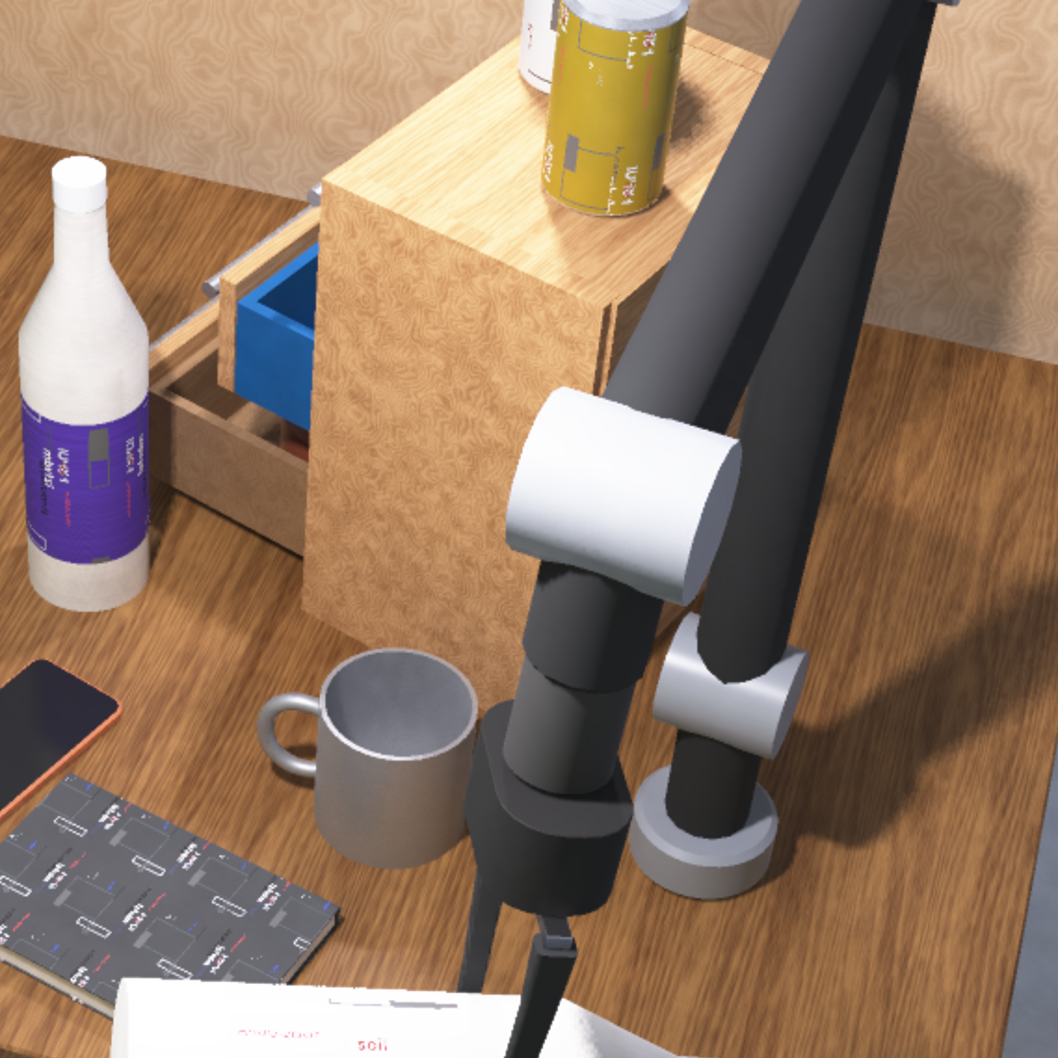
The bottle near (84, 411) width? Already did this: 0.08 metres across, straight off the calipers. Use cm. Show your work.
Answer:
Actual size = 8.0 cm (as stated)
There's nothing to calculate: the width is 8.0 cm.
